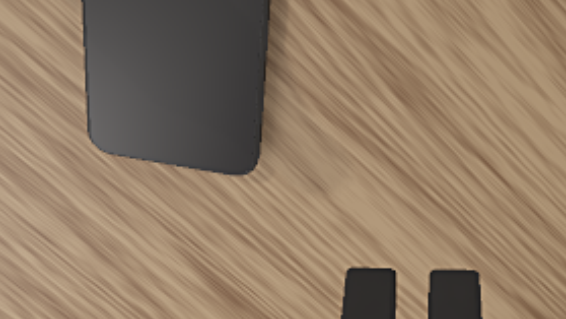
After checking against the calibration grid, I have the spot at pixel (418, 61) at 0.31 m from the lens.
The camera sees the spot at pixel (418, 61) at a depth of 0.31 m.
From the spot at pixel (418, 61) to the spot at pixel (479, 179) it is 0.05 m.
